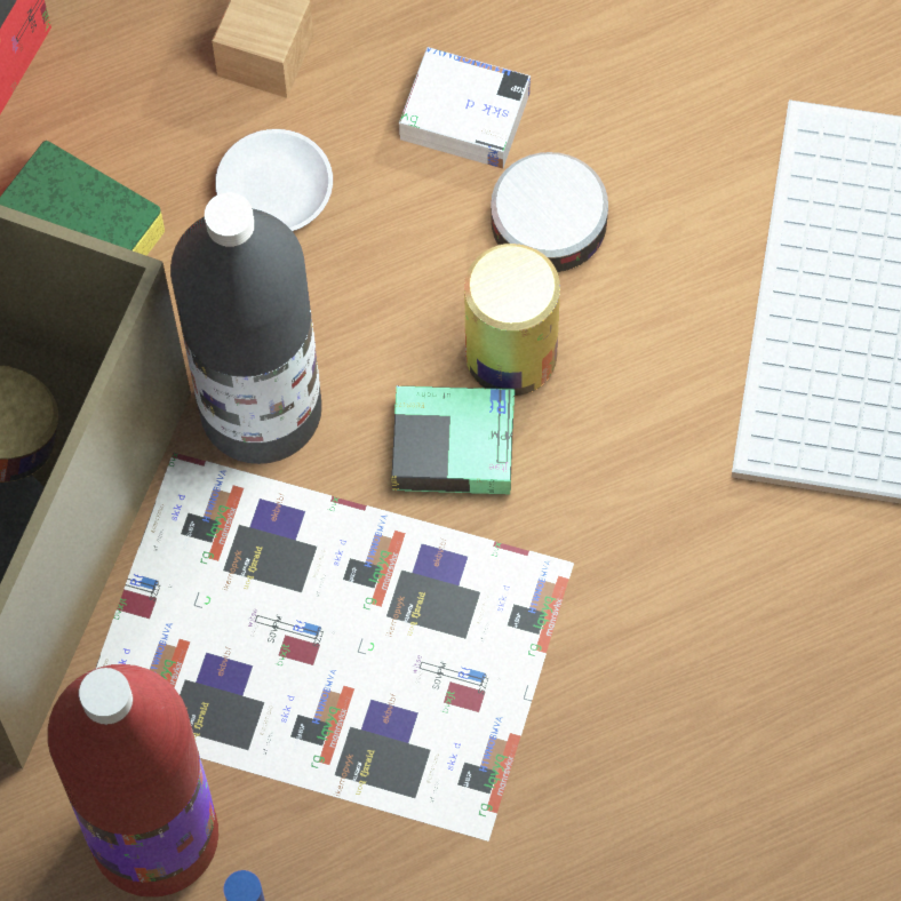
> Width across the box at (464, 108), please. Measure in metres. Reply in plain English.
Edge to edge, the box at (464, 108) spans 0.08m.
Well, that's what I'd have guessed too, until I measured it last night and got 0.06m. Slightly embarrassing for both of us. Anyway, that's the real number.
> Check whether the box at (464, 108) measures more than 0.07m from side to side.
no
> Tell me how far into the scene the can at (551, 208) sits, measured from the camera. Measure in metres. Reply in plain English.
The z-distance from the camera to the can at (551, 208) is 1.73m.
